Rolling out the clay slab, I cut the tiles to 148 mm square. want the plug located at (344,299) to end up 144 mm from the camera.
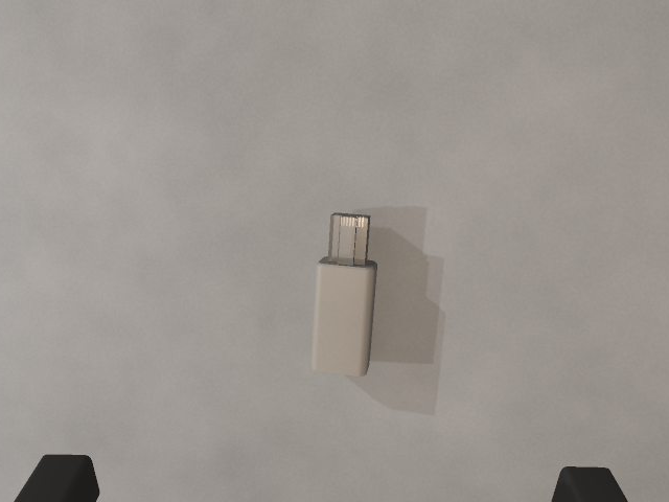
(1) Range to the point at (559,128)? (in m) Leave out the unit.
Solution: 0.152
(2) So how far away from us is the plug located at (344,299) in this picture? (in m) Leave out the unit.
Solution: 0.159
